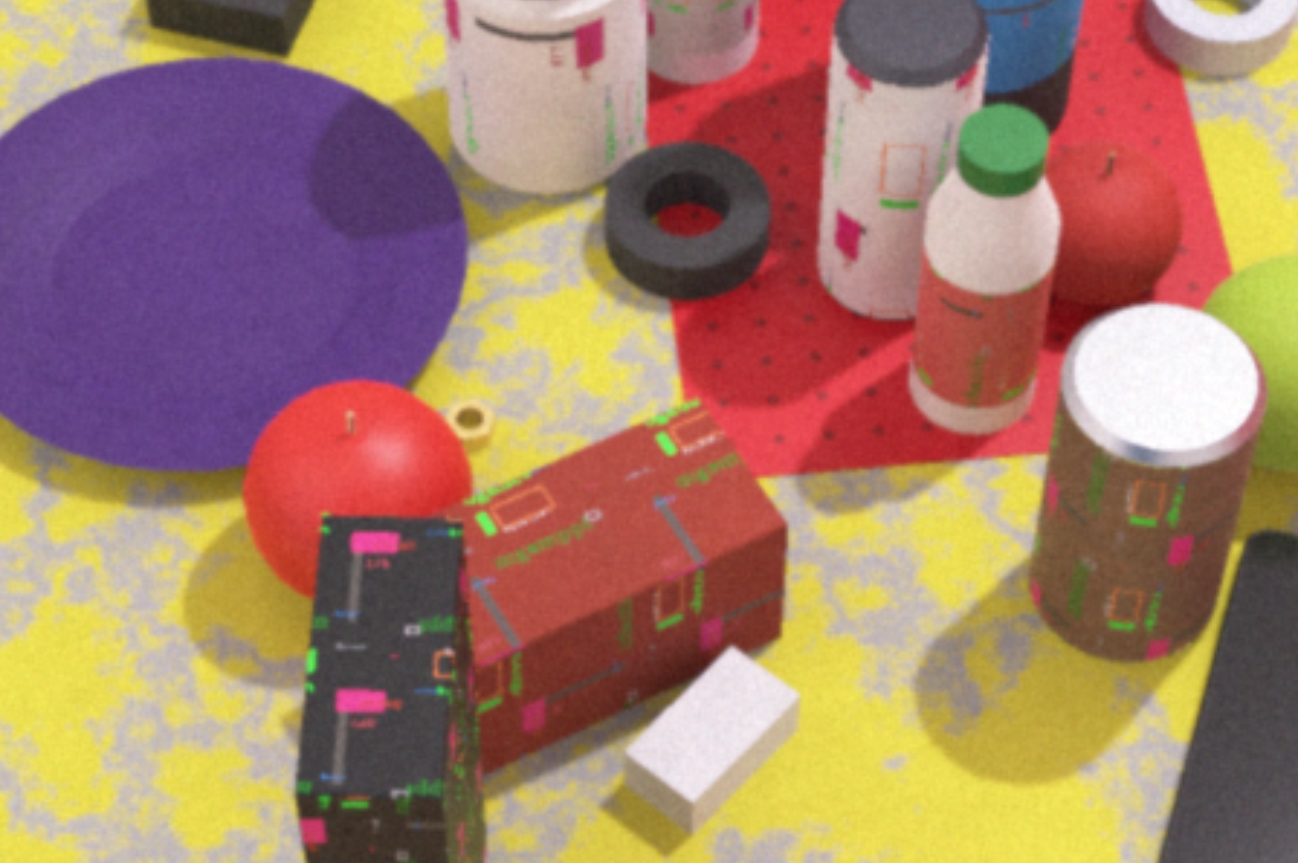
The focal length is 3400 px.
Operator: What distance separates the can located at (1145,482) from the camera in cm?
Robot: Roughly 108.1 cm from the viewpoint.
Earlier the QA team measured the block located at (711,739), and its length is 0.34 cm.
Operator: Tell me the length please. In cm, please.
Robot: About 5.9 cm, going by the photo. Is 0.34 cm a typo?
